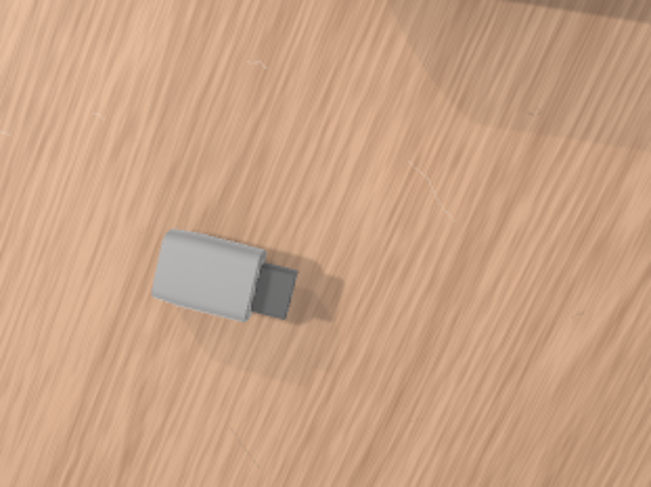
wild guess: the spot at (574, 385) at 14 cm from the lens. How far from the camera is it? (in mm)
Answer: 186 millimeters.
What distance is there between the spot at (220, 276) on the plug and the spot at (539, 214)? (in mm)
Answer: 77 millimeters.
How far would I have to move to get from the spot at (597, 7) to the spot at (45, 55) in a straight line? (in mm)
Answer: 128 millimeters.
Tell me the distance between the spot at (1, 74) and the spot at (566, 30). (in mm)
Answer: 132 millimeters.
